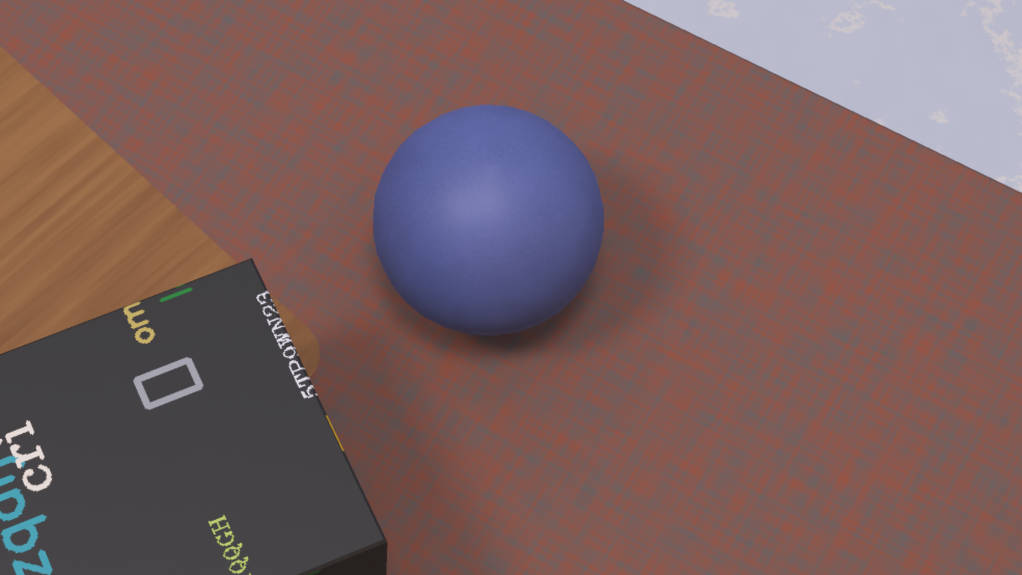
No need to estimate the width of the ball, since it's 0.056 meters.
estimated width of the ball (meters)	0.056
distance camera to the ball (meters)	0.536
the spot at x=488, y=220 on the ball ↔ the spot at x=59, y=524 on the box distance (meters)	0.124
